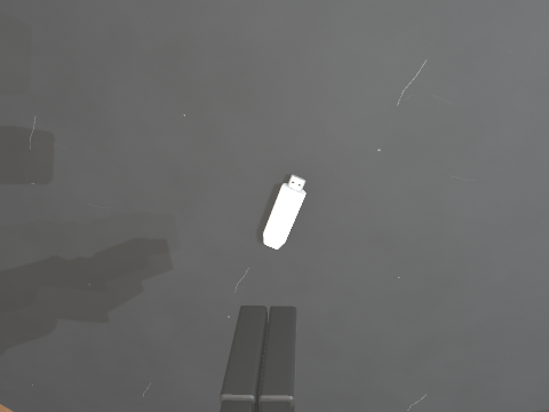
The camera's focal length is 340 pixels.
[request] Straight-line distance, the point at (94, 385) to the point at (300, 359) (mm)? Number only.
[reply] 191
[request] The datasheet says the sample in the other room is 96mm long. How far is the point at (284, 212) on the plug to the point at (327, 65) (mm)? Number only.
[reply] 79
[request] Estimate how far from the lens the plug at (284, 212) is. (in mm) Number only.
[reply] 191
